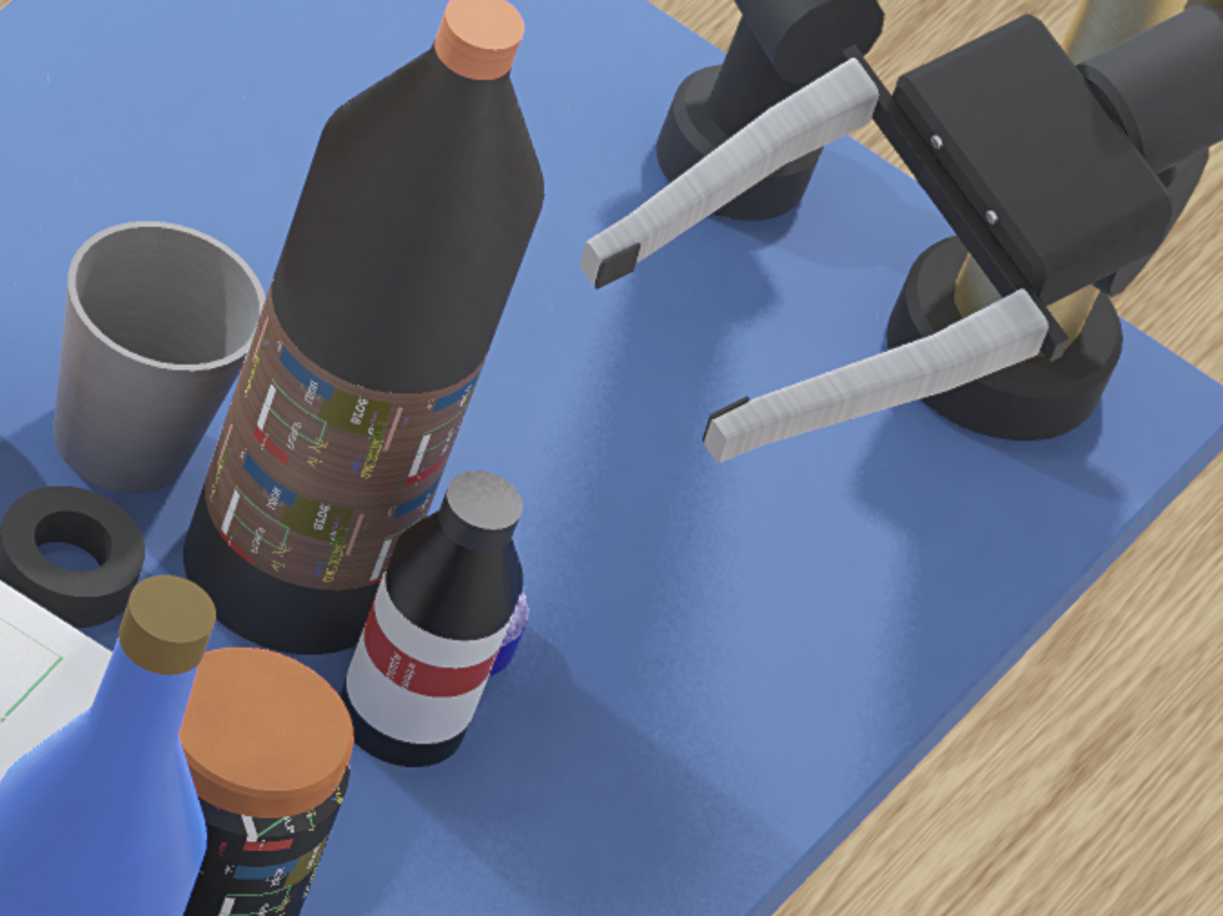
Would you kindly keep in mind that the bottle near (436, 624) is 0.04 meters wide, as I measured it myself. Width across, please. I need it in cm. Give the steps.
Real size = 4.0 cm (given)
No estimate is needed, so the answer is 4.0 cm.
